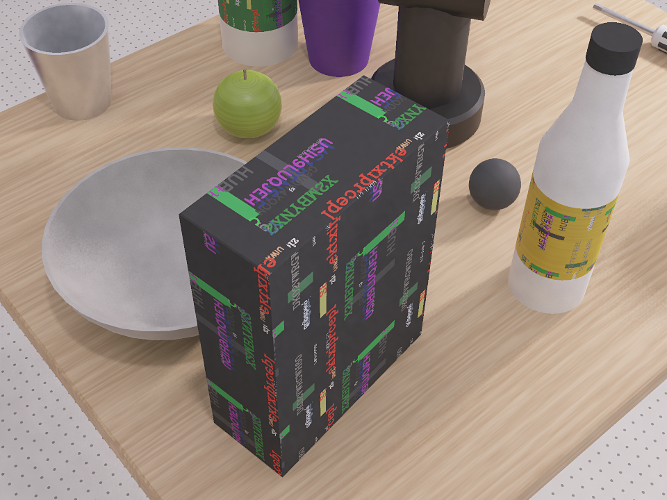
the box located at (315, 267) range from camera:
49.1 centimeters.
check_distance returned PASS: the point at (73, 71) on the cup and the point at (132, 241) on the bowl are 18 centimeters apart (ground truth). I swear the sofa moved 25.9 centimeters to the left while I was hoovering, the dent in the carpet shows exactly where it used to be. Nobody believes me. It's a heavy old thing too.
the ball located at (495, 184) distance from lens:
79.2 centimeters.
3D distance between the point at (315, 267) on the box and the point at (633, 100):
53.6 centimeters.
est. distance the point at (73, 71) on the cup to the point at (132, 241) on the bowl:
18 centimeters.
